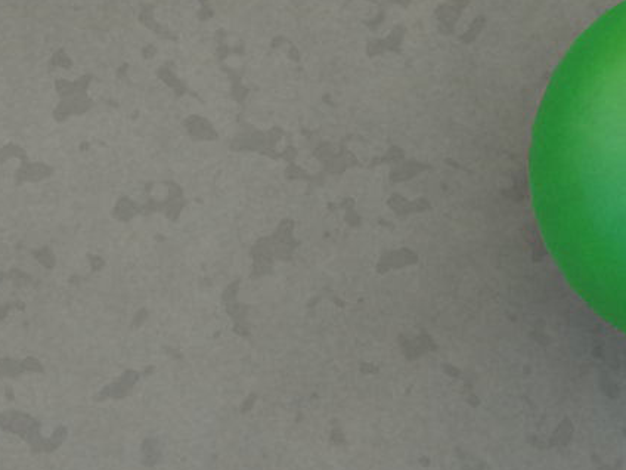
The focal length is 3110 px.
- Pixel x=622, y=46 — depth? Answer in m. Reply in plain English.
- About 0.306 m.
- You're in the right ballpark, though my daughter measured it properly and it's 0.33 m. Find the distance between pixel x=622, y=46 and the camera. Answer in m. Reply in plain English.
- That's 0.33 m.
